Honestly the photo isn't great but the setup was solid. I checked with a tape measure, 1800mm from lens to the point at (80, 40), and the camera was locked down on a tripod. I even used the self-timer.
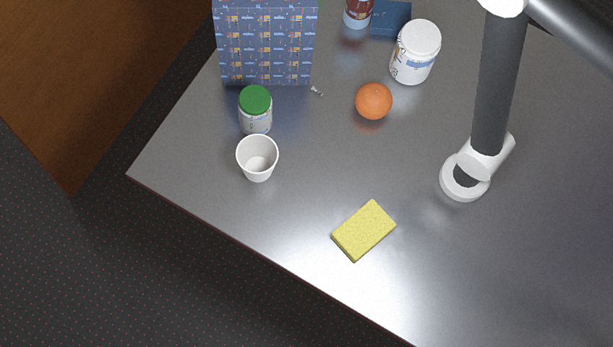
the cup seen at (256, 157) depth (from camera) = 1521mm
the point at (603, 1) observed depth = 2574mm
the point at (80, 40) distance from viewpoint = 1800mm
